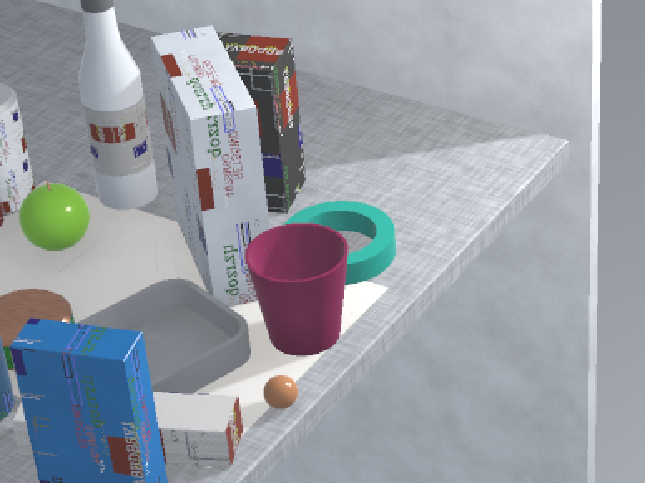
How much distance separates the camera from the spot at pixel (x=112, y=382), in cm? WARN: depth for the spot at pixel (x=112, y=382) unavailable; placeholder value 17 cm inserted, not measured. Around 144 cm
